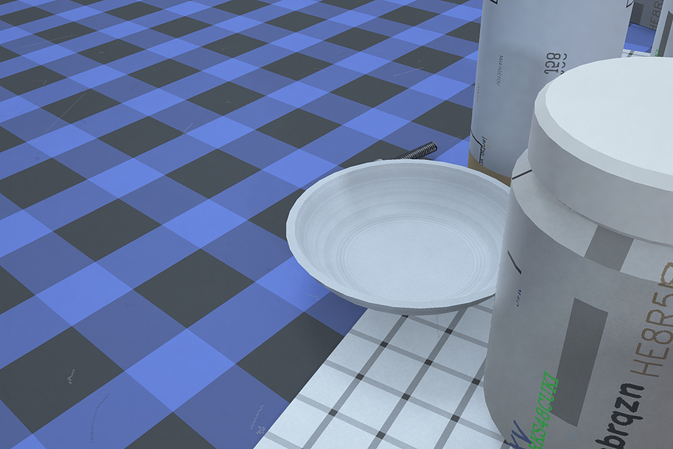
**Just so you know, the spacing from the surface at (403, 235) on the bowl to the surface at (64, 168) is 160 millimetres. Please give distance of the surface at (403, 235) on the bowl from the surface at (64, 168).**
160 millimetres

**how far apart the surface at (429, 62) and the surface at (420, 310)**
about 229 millimetres

